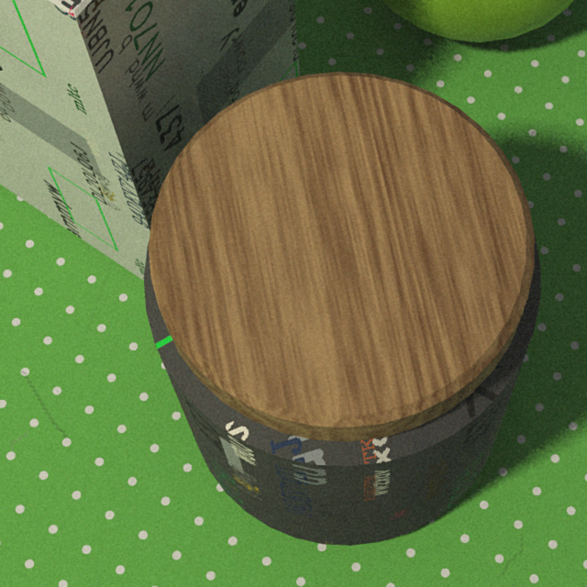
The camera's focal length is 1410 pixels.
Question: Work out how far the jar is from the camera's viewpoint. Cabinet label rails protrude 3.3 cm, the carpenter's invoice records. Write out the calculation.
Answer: Physical span ≈ 8.4 cm
Endpoints: (169, 379), (532, 228)
Apparent span = √((532 - 169)² + (379 - 228)²) = 393 px
Depth = focal length × physical span / apparent span = 1410 × 8.4 / 393 = 30.1 cm
